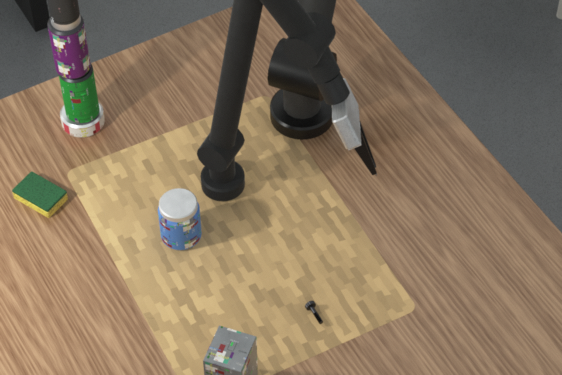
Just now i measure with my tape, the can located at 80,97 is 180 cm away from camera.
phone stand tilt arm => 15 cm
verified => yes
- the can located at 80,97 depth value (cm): 180
